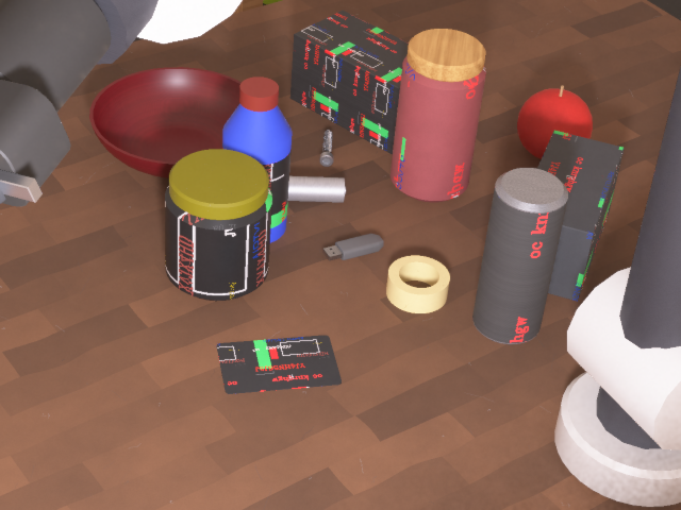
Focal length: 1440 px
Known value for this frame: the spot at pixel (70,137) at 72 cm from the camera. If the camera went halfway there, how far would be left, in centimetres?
That comes to 36 cm.

